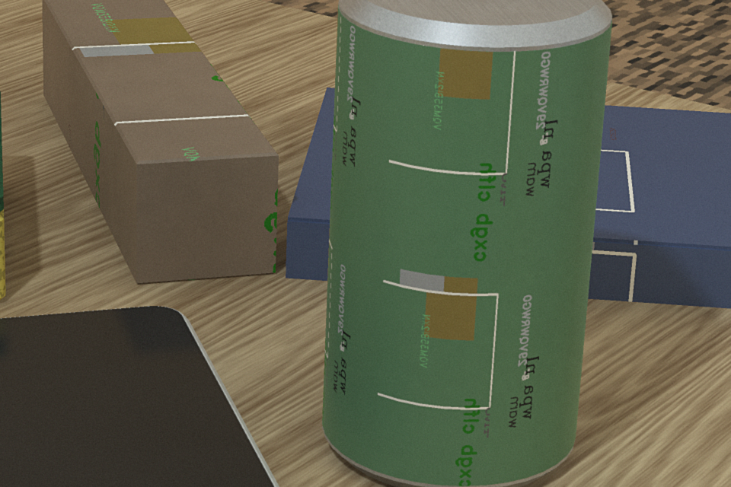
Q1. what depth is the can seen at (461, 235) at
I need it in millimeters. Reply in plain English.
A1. Around 512 mm.

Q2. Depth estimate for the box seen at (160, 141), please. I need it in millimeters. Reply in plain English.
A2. That's 657 mm.

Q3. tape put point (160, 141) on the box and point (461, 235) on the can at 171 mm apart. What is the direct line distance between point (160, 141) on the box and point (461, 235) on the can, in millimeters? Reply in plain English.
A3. Using the given value, 171 mm.

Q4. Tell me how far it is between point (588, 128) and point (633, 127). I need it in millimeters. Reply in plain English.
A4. I get 236 mm.

